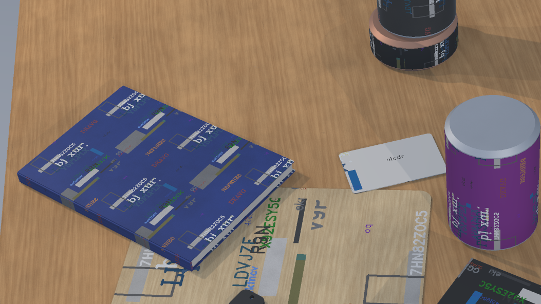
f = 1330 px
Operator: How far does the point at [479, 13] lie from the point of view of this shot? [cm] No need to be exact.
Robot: 131 cm
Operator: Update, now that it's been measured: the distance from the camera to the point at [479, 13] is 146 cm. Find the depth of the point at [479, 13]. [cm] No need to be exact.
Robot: 146 cm
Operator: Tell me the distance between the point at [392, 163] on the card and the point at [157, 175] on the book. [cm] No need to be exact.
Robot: 23 cm
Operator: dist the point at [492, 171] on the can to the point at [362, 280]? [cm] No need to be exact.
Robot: 16 cm
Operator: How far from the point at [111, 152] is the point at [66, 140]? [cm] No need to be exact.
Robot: 5 cm
